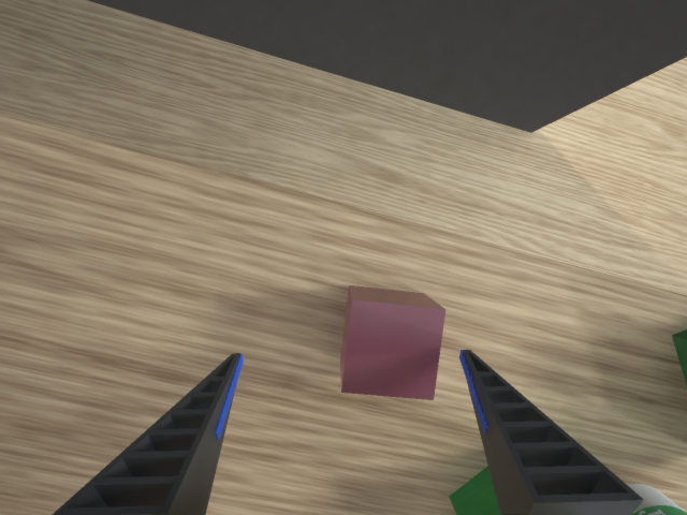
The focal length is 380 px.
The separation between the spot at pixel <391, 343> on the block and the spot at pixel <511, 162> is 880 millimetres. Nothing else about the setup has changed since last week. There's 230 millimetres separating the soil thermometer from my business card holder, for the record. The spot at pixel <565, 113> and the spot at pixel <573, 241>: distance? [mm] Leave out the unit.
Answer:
328
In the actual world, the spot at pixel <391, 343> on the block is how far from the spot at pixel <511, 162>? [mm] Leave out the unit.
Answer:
880
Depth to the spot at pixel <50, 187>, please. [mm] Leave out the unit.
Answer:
166
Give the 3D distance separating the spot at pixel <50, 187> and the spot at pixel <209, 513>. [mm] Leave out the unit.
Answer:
163
